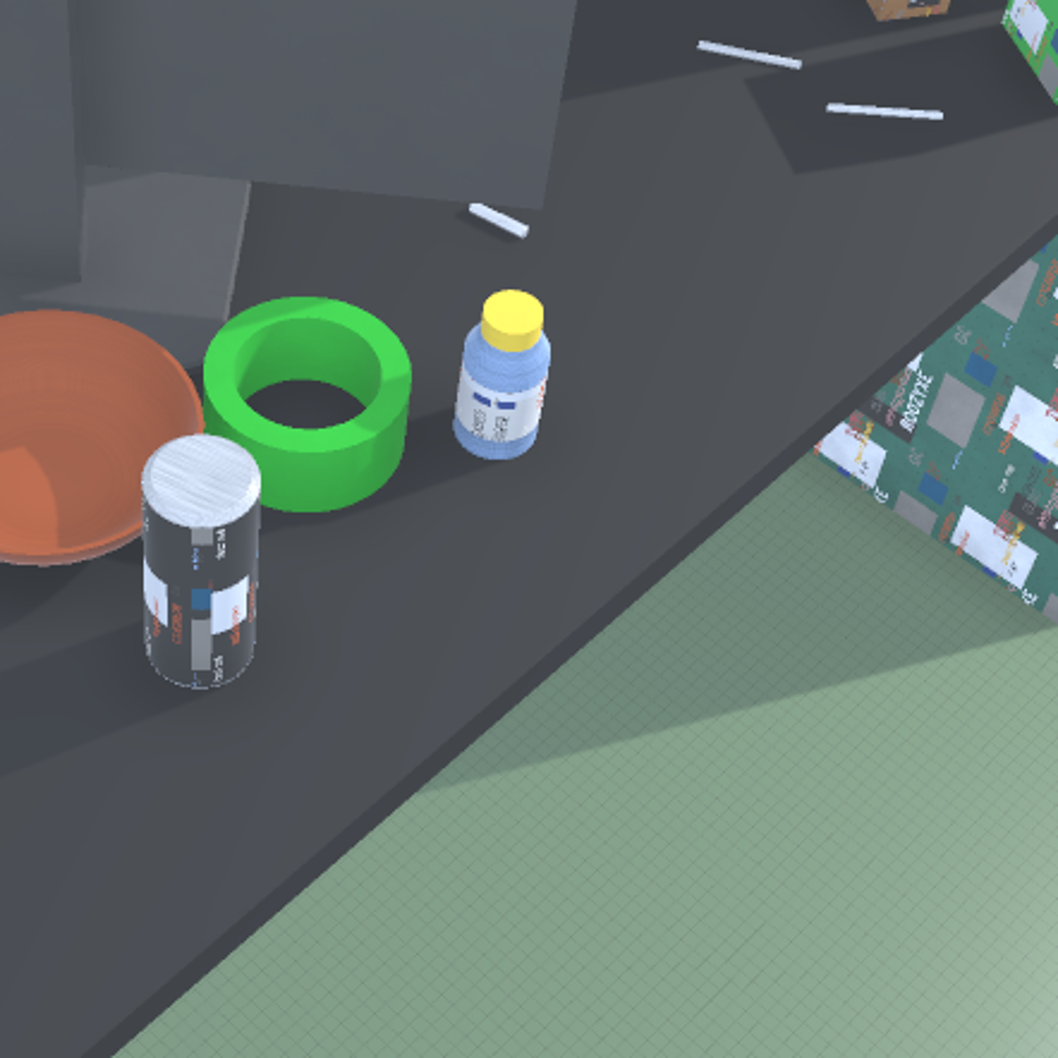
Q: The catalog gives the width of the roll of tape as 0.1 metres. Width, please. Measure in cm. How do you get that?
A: Real span = 10.0 cm (from the question)
No estimate is needed, so the answer is 10.0 cm.
